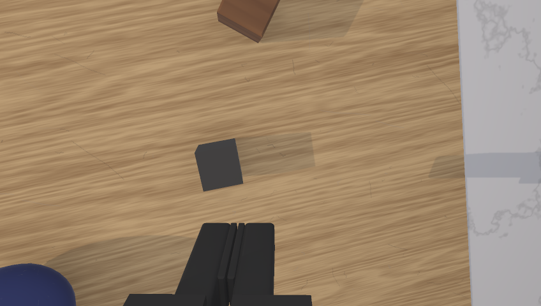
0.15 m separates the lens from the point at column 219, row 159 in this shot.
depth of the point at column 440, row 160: 0.19 m
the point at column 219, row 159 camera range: 0.15 m
